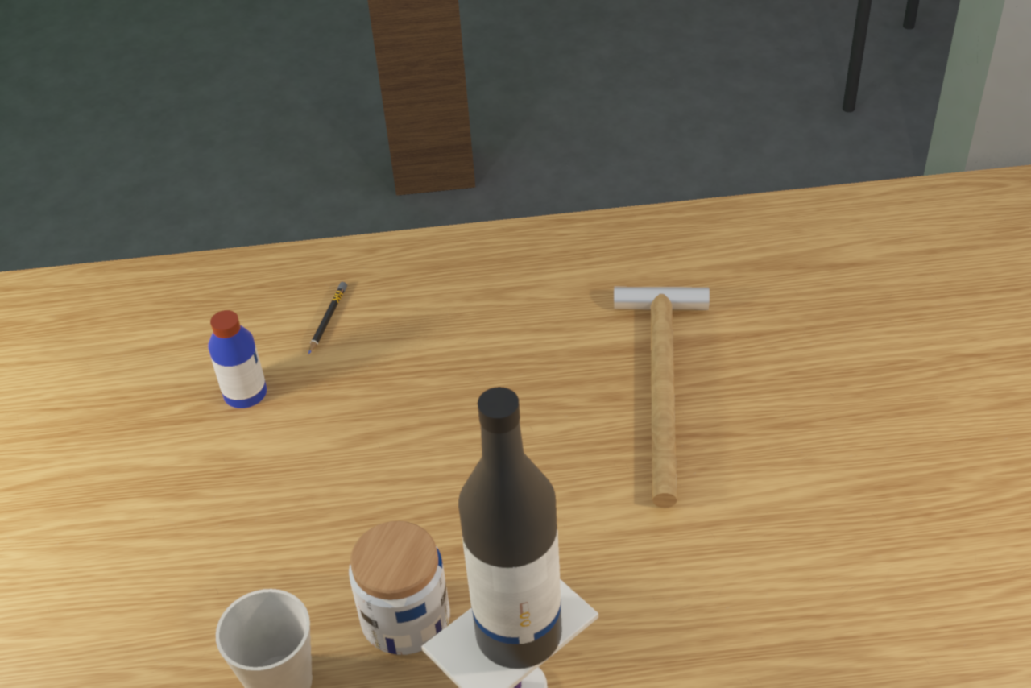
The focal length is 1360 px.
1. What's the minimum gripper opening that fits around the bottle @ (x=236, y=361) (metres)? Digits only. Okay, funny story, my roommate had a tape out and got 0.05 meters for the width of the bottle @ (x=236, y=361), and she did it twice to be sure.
0.05
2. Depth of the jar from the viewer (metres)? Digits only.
1.27
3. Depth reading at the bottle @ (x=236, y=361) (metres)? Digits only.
1.53
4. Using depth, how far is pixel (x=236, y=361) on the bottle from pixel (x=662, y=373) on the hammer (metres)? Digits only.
0.48
